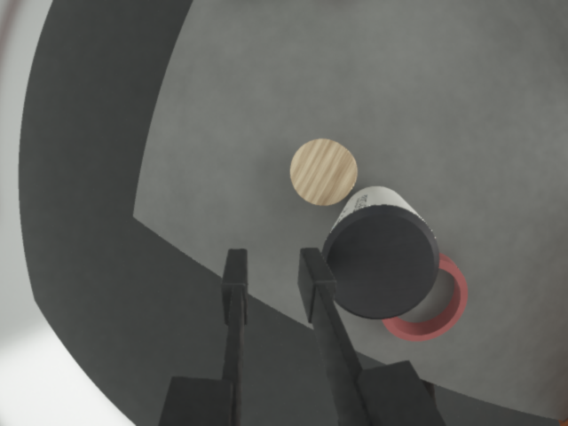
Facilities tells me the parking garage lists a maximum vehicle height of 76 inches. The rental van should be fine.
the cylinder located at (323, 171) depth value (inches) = 8.1
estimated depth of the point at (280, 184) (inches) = 10.3
